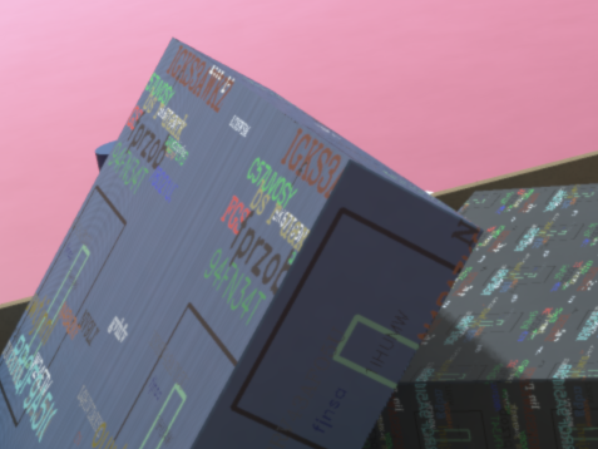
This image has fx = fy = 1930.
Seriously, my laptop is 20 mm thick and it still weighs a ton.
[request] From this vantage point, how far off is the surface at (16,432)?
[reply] Approx. 820 mm.
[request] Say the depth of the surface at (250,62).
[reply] Approx. 1727 mm.
